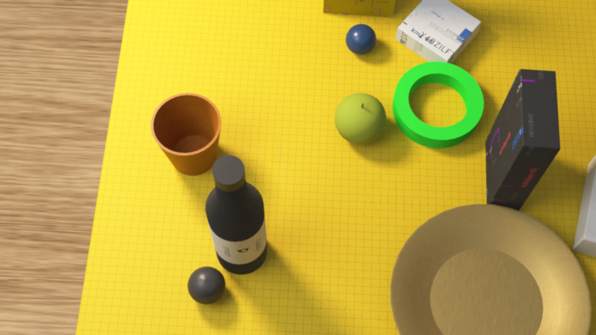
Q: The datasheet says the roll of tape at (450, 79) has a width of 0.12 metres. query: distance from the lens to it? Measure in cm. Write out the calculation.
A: True size = 12.0 cm (given)
Endpoints: (394, 92), (480, 117)
Apparent size = √((480 - 394)² + (117 - 92)²) = 90 px
Focal length ≈ 850 px
Distance = focal length × true size / apparent size = 850 × 12.0 / 90 = 113.3 cm
